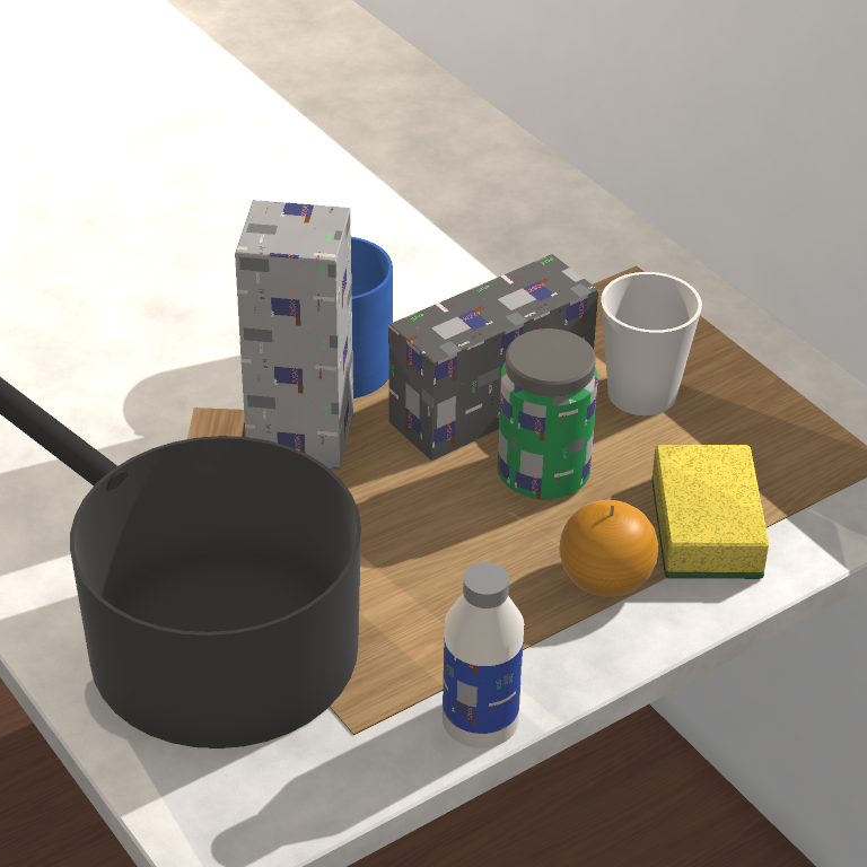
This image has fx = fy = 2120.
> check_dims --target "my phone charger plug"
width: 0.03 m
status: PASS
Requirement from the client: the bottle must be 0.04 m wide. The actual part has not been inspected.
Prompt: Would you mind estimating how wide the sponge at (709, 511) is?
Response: That'd be about 0.08 m.

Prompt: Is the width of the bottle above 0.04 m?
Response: Yep.

